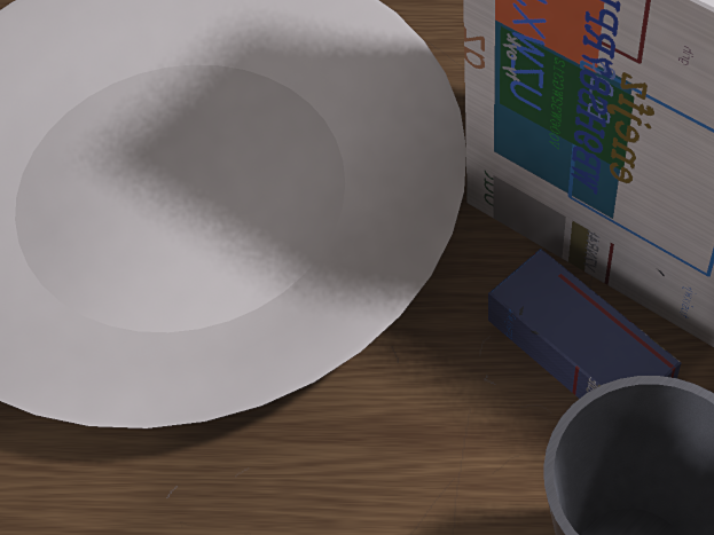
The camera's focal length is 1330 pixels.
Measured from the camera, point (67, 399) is 48.3 cm away.
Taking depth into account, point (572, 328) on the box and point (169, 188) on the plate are 17.9 cm apart.
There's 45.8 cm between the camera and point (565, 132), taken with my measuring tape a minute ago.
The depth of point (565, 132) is 45.8 cm.
